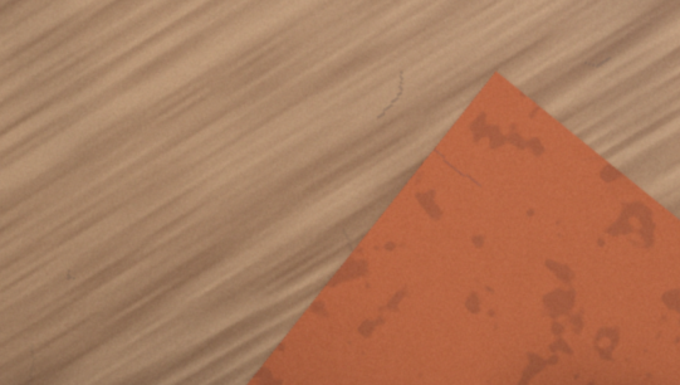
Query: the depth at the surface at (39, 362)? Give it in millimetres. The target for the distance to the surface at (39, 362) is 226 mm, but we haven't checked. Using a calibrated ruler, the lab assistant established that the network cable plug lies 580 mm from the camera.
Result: 167 mm or so.
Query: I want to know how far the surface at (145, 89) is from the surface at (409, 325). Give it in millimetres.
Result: About 70 mm.
